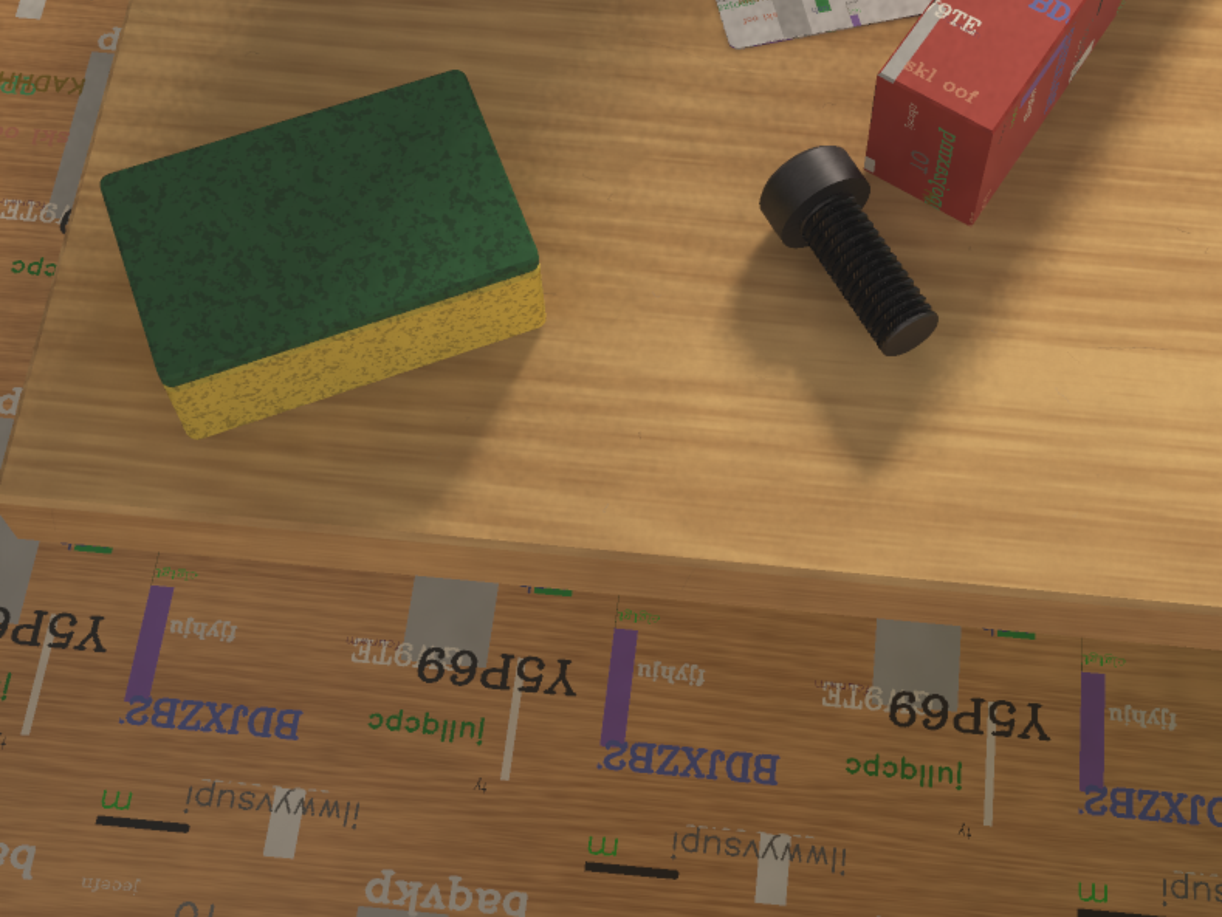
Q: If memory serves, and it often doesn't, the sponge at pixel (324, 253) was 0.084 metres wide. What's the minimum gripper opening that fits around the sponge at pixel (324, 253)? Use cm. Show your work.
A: Depth ≈ 57.9 cm
Edge pixels: (138, 311), (512, 188)
Size in the image = √((512 - 138)² + (311 - 188)²) = 394 px
Focal length ≈ 2080 px
Physical size = depth × size in the image / focal length = 57.9 × 394 / 2080 = 11.0 cm
